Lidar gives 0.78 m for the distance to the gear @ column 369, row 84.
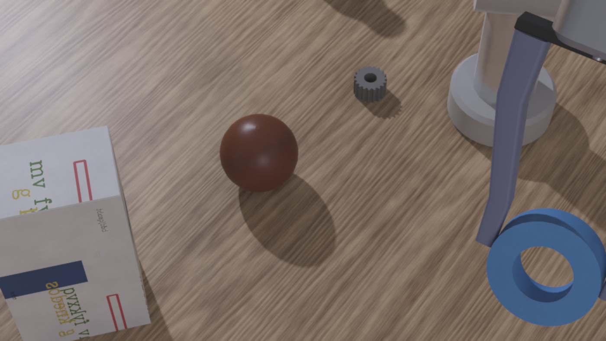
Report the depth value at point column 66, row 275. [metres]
Approx. 0.609 m

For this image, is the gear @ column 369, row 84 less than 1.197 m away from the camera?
Yes

